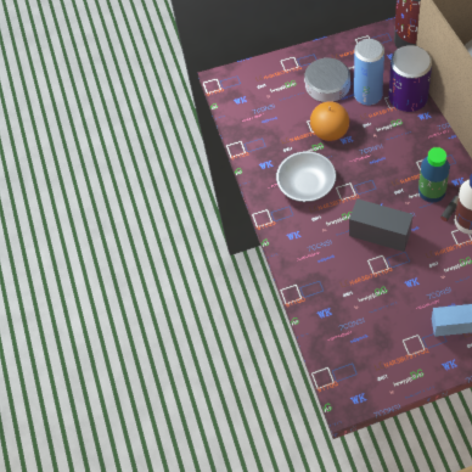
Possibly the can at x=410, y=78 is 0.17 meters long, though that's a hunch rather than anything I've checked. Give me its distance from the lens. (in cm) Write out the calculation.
Physical span: about 12.1 cm
Endpoints: (407, 111), (412, 47)
Span in the image = sqrt((412 - 407)^2 + (111 - 47)^2) = 64 px
Focal length: about 940 px
Depth = focal length * physical span / span in the image = 940 * 12.1 / 64 = 177.7 cm
